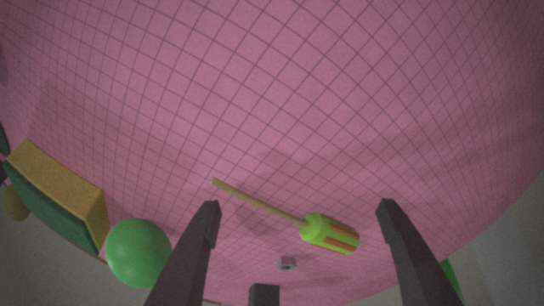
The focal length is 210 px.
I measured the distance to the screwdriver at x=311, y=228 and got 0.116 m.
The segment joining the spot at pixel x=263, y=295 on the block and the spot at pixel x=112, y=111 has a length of 0.251 m.
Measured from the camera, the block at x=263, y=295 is 0.215 m away.
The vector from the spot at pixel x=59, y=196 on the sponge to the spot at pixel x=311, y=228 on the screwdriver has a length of 0.184 m.
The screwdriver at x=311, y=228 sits 0.116 m from the camera.
